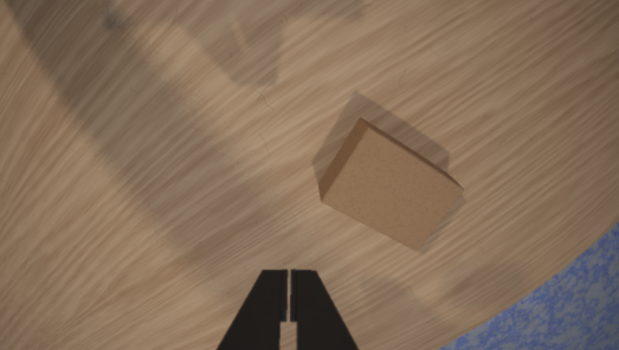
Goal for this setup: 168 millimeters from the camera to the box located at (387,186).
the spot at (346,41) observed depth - 192 millimeters
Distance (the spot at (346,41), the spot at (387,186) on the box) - 88 millimeters
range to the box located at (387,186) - 196 millimeters
